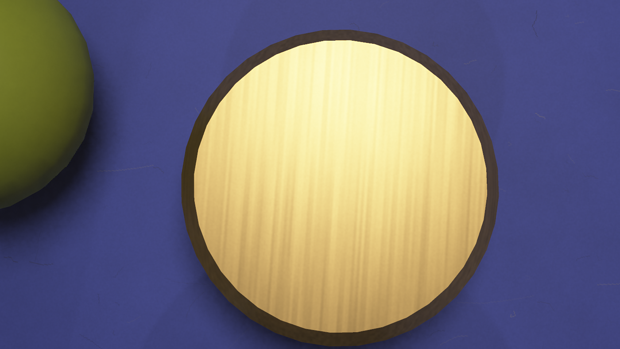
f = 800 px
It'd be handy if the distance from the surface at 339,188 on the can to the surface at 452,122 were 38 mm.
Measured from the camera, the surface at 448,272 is 207 mm away.
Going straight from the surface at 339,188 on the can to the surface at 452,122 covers 35 mm.
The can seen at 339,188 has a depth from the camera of 209 mm.
